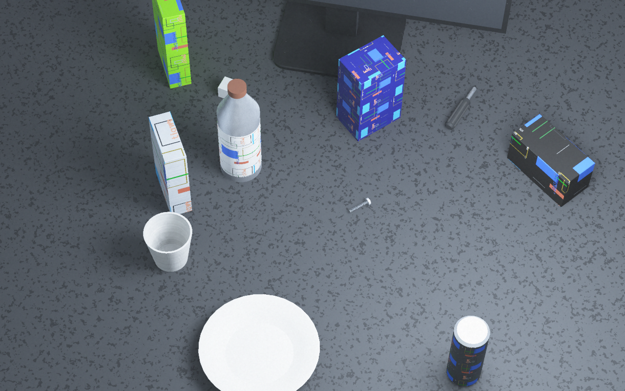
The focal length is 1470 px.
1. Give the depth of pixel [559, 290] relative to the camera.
About 7.7 feet.
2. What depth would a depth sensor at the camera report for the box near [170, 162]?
About 7.6 feet.
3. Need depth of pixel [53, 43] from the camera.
About 8.6 feet.
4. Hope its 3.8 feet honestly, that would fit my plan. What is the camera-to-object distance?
About 8.6 feet.
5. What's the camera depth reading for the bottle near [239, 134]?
About 7.7 feet.
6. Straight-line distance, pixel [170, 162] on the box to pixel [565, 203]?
About 2.2 feet.
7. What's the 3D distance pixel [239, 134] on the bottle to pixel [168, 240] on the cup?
About 0.7 feet.
